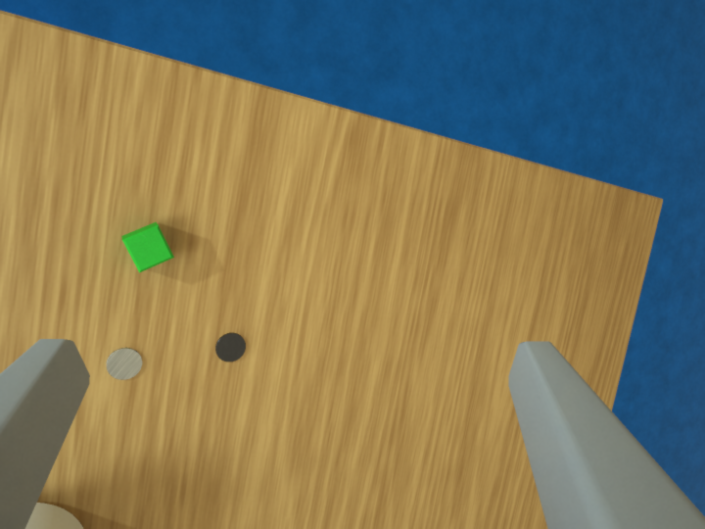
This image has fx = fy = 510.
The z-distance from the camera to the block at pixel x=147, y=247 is 30.5 cm.
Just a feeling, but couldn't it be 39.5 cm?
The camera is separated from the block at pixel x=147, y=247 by 30.5 cm.
